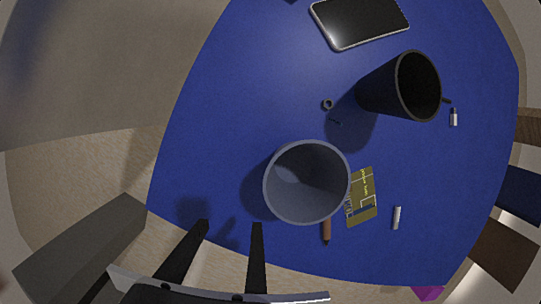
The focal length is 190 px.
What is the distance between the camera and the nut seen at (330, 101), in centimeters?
Estimated at 22 centimetres.
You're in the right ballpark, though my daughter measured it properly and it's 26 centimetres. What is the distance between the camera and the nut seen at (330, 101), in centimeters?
The stated value is 26 centimetres.
